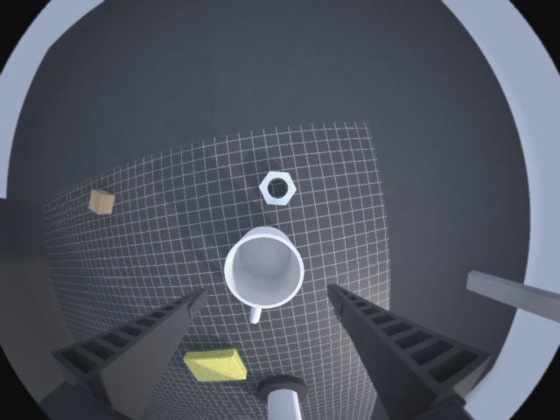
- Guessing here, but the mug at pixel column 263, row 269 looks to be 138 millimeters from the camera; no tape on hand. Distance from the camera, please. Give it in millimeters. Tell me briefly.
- The camera is separated from the mug at pixel column 263, row 269 by 241 millimetres.
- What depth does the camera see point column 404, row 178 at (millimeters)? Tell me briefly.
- Measured from the camera, point column 404, row 178 is 1033 millimetres away.
